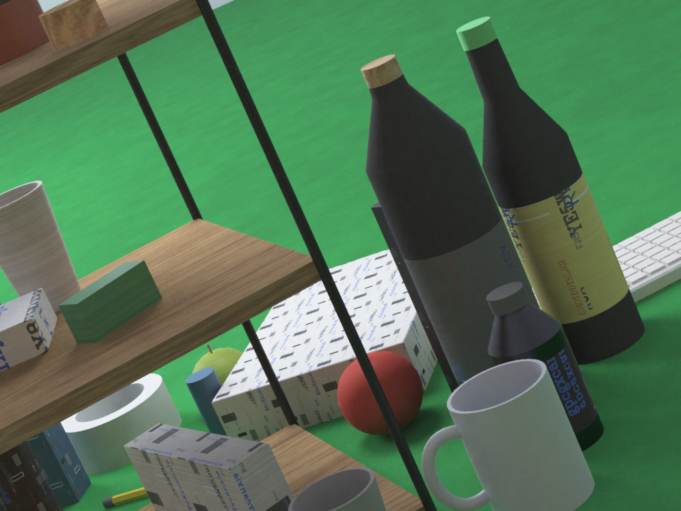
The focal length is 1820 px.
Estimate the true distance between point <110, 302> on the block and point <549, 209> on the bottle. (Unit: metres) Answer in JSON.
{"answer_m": 0.38}
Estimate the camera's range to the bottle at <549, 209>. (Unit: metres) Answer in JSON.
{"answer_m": 1.5}
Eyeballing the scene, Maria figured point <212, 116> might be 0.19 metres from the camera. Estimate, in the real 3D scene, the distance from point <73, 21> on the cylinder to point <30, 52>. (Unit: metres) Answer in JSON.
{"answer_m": 0.09}
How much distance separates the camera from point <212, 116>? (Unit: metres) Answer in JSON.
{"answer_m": 3.4}
